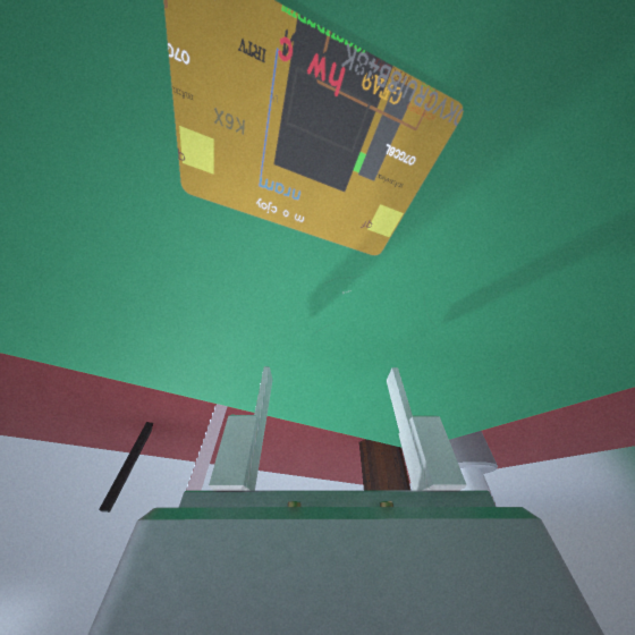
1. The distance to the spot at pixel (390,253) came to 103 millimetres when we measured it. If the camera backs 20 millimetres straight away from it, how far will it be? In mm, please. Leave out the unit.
123
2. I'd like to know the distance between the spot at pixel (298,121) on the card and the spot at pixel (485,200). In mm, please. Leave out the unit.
76
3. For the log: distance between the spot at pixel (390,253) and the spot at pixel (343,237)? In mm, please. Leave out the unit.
24
